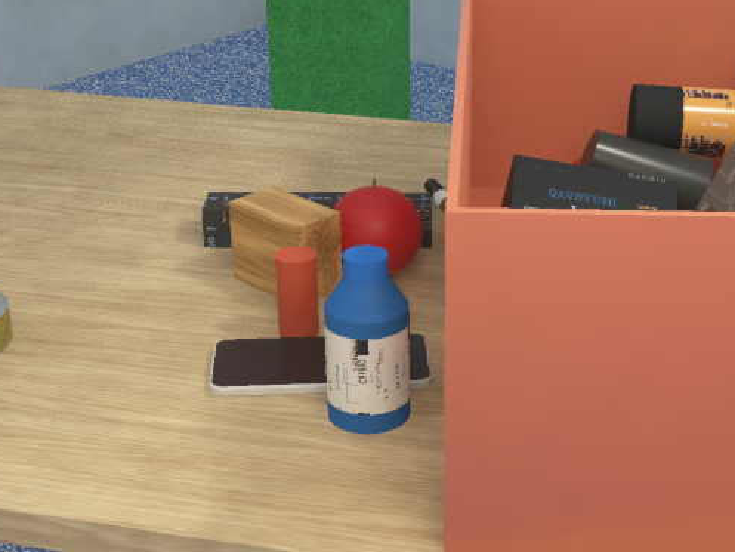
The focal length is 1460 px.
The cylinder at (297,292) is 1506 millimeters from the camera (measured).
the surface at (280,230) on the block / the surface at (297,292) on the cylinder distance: 104 millimeters
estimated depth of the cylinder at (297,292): 1506 millimeters
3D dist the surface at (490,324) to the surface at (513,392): 61 millimeters
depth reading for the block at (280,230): 1584 millimeters
